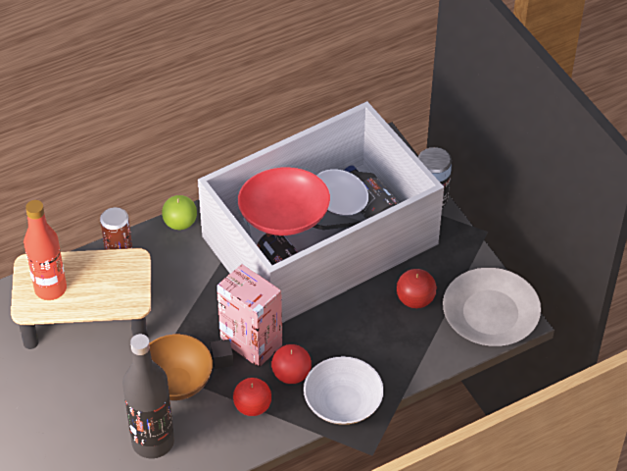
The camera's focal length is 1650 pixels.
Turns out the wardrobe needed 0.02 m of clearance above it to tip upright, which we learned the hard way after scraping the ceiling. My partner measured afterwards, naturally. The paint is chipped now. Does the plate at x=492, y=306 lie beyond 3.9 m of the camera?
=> no
